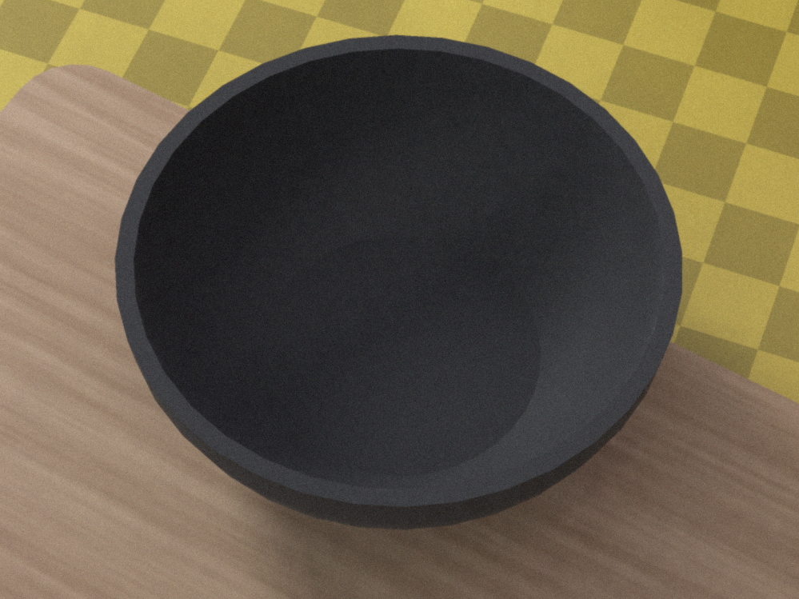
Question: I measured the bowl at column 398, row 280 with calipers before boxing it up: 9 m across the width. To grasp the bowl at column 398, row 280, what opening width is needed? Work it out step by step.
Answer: 9 m can't be right, so I'll go by the picture.
Depth ~ 39.4 cm
Edge pixels: (137, 178), (652, 379)
Apparent size = sqrt((652 - 137)**2 + (379 - 178)**2) = 553 px
Focal length ~ 2450 px
True size = depth * apparent size / focal length = 39.4 * 553 / 2450 = 8.9 cm
